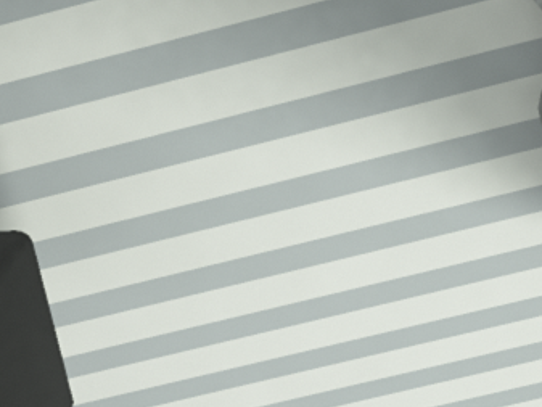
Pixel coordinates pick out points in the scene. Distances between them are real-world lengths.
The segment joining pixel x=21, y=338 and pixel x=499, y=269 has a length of 69 mm.
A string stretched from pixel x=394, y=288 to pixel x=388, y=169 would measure 24 mm.
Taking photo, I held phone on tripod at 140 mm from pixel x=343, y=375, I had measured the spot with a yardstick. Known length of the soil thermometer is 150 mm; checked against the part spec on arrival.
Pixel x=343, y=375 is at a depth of 140 mm.
